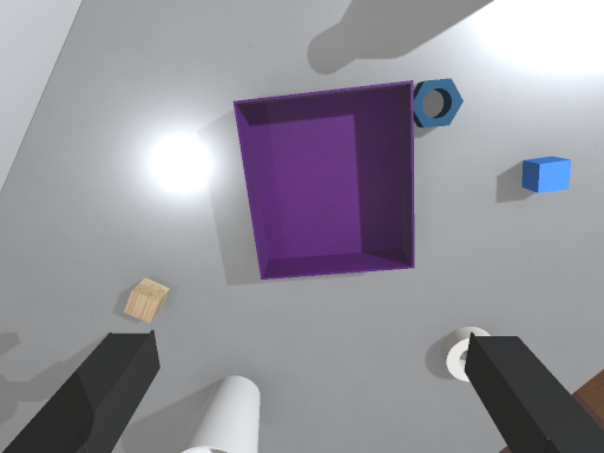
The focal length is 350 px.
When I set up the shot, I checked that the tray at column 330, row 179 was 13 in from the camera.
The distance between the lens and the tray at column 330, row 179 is 13 in.
